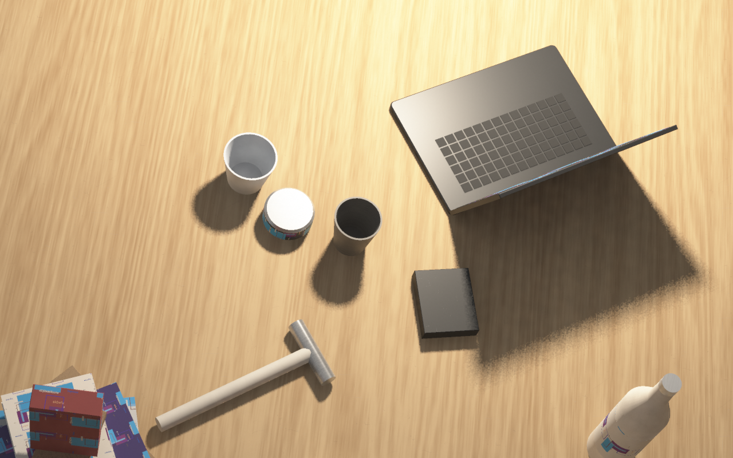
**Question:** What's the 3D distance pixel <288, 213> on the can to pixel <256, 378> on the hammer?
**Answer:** 1 ft.

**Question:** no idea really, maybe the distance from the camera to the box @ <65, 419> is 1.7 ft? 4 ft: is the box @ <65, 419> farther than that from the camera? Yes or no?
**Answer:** Yes.

